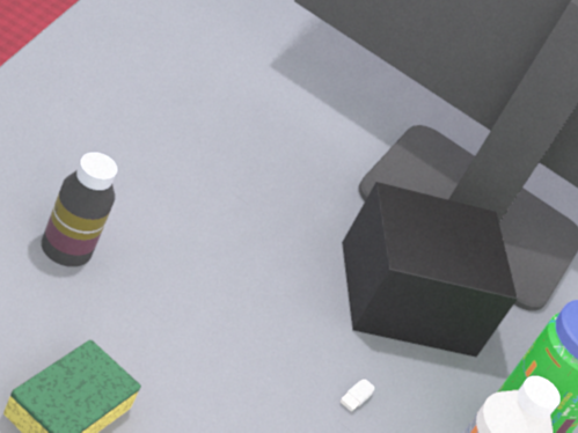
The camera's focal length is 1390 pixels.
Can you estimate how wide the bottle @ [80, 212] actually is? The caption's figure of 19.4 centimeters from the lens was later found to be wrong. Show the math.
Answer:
Distance ≈ 114.6 cm
Endpoints: (56, 200), (107, 219)
Size in pixels = √((107 − 56)² + (219 − 200)²) = 54 px
True size = distance × size in pixels ÷ focal length = 114.6 × 54 ÷ 1390 = 4.5 cm
